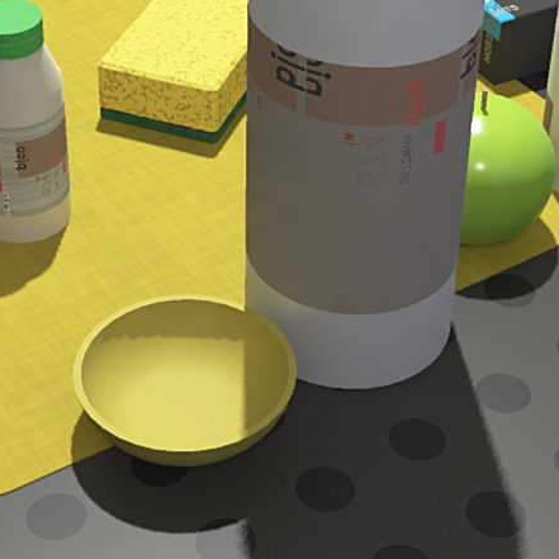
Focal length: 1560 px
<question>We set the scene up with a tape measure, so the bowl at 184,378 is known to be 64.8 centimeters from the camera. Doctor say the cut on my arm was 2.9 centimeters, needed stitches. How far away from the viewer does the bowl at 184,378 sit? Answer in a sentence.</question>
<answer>The depth of the bowl at 184,378 is 64.8 centimeters.</answer>
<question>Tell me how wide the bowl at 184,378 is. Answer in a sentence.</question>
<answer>In reality, the bowl at 184,378 is 8.8 centimeters wide.</answer>
